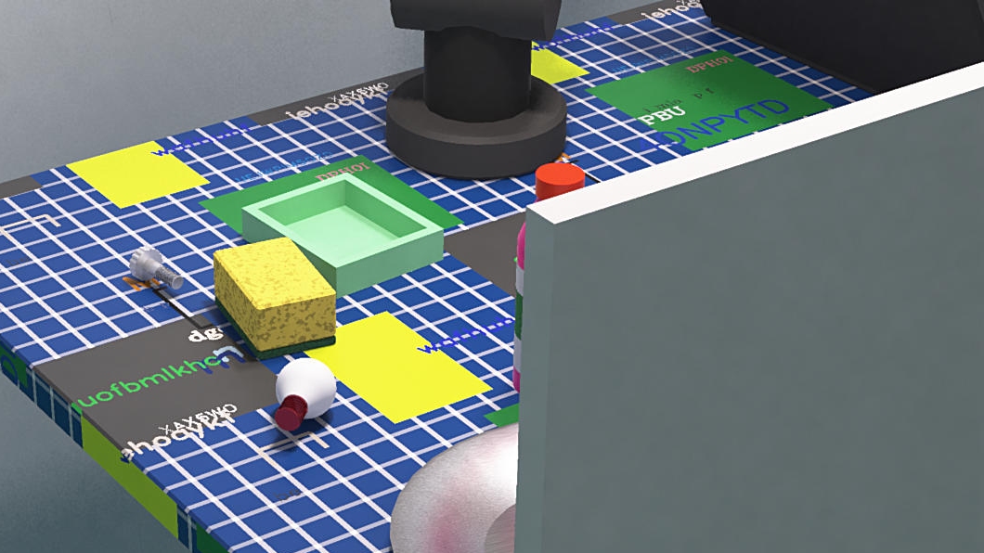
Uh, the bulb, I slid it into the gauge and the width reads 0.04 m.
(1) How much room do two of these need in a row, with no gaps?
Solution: It works out to 0.08 m.
